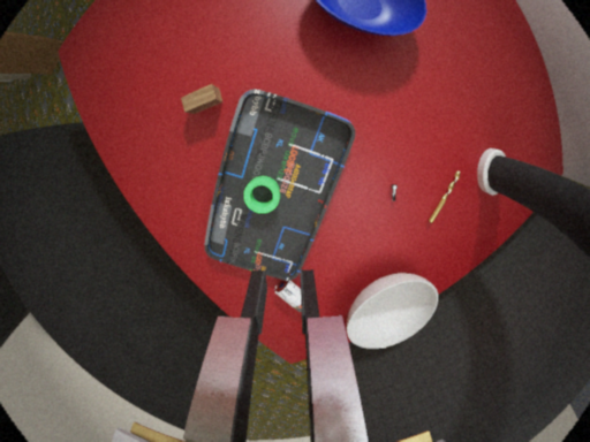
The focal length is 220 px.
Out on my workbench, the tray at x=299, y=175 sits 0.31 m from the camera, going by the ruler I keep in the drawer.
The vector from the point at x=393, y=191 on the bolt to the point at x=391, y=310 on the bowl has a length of 0.27 m.
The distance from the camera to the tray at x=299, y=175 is 0.31 m.
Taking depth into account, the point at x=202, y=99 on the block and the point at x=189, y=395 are 0.72 m apart.
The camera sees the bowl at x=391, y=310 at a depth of 0.42 m.
